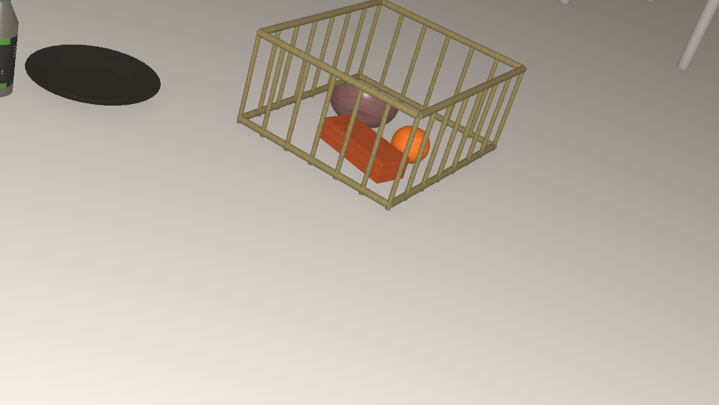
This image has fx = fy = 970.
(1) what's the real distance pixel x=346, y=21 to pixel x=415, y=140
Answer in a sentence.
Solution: Measured in 3D, the distance from pixel x=346, y=21 to pixel x=415, y=140 is 266 millimeters.
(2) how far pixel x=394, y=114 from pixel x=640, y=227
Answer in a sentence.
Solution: The vector from pixel x=394, y=114 to pixel x=640, y=227 has a length of 430 millimeters.
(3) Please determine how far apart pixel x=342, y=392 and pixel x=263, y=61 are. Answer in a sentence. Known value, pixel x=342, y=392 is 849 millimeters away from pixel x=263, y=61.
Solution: Pixel x=342, y=392 and pixel x=263, y=61 are 849 millimeters apart.
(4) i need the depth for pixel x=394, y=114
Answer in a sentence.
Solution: Pixel x=394, y=114 is at a depth of 1604 millimeters.
